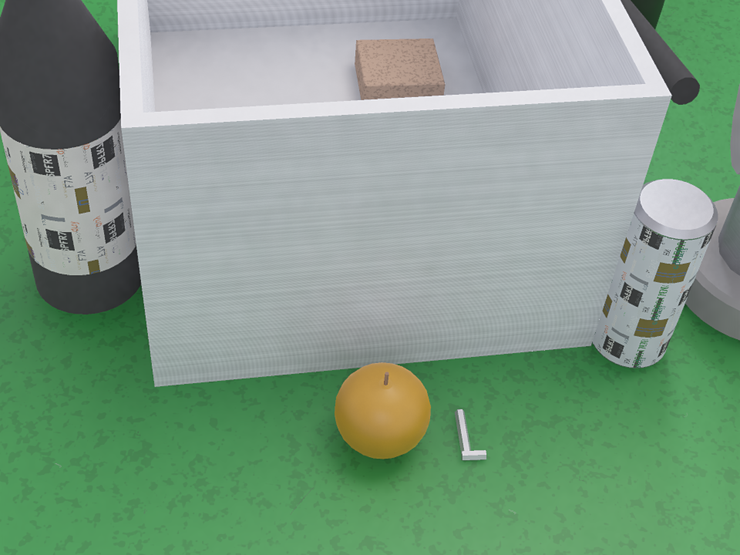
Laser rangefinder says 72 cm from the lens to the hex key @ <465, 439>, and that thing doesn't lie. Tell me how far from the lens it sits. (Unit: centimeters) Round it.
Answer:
72 cm.
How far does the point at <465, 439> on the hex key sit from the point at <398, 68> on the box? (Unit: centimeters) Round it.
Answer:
35 cm.
